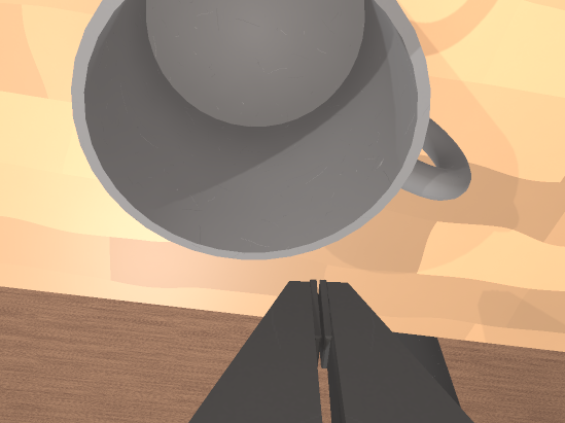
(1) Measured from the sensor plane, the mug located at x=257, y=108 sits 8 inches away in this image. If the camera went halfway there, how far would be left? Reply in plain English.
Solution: That would be 4 inches.
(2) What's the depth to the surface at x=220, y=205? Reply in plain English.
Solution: The surface at x=220, y=205 sits 6.4 inches from the camera.
